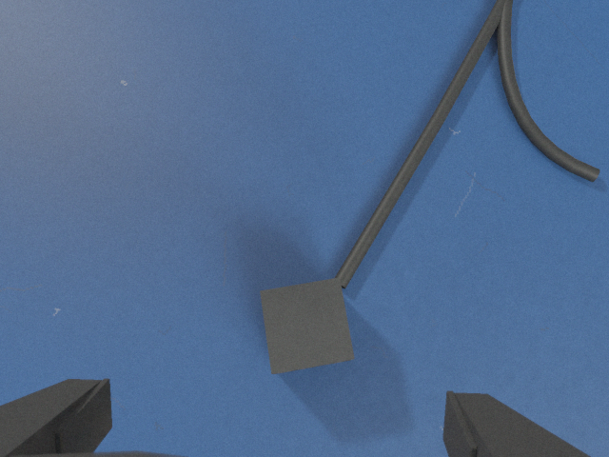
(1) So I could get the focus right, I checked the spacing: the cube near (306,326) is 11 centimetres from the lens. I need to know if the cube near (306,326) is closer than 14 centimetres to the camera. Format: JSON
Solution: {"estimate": true}
